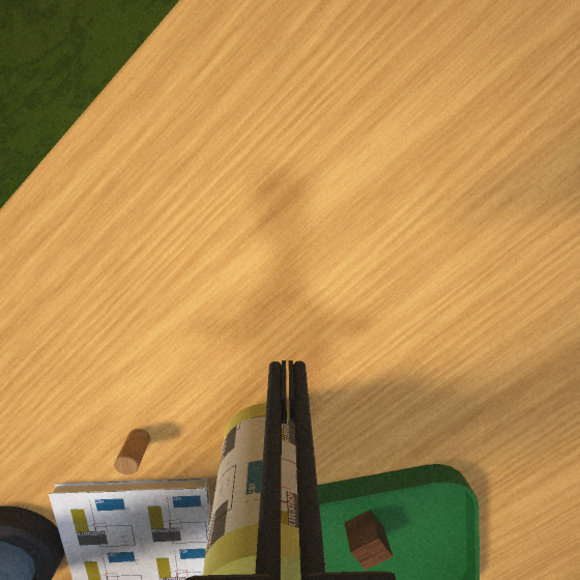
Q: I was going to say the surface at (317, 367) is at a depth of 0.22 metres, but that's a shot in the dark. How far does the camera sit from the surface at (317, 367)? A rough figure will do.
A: ~0.29 metres
